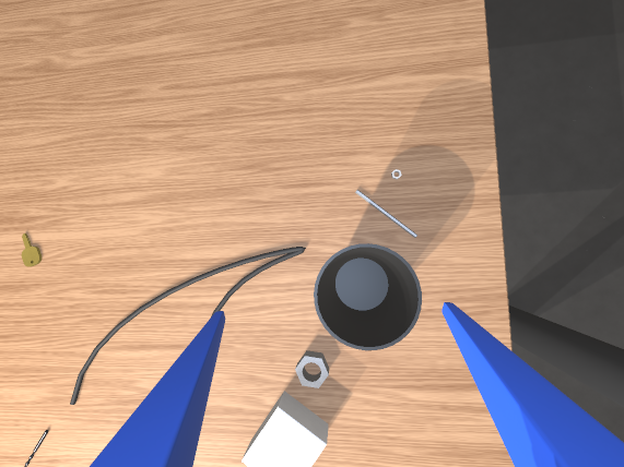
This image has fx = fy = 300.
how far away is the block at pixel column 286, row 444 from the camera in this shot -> About 12.3 inches.
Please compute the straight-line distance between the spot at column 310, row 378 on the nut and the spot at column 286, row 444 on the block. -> That's roughly 2.6 inches.
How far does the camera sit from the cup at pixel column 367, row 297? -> 13.3 inches.
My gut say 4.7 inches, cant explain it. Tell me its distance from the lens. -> I'd say 13.3 inches.
